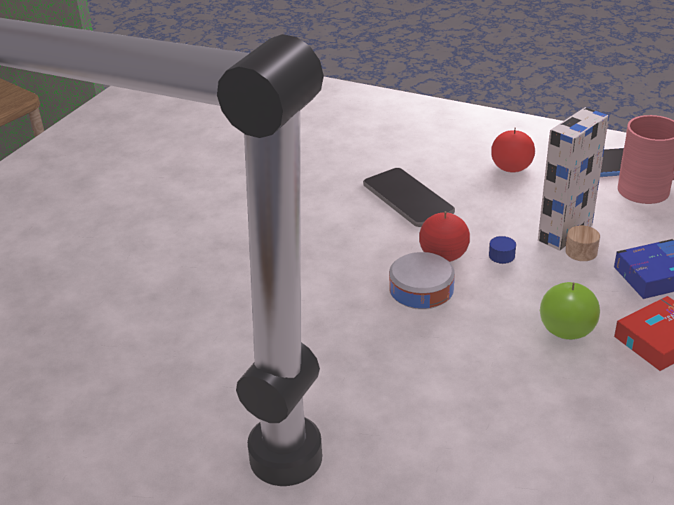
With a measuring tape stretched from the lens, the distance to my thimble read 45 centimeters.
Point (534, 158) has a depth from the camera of 152.1 centimeters.
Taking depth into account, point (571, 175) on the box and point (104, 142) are 79.4 centimeters apart.
